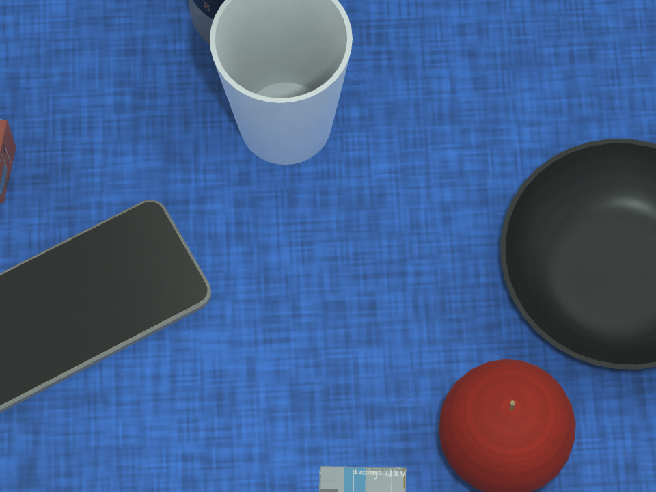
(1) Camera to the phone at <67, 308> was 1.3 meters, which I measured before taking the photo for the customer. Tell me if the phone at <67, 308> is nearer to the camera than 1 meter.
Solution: no
